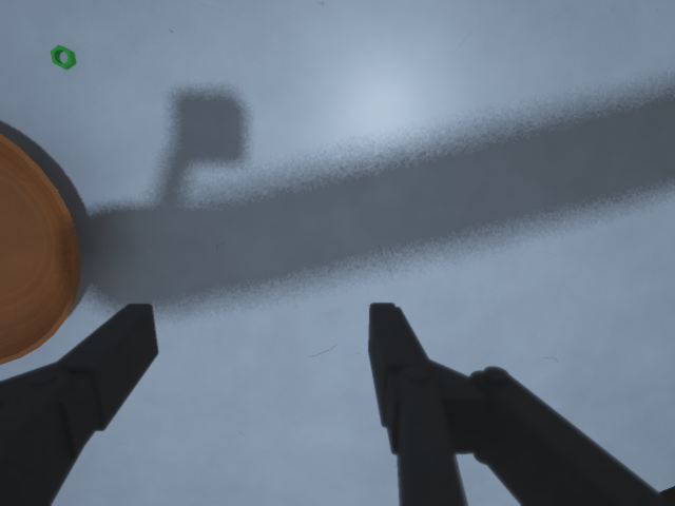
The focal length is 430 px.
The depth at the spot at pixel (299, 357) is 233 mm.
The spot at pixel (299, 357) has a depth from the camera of 233 mm.
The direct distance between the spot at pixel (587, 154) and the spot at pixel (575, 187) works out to 16 mm.
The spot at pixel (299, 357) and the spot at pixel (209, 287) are 61 mm apart.
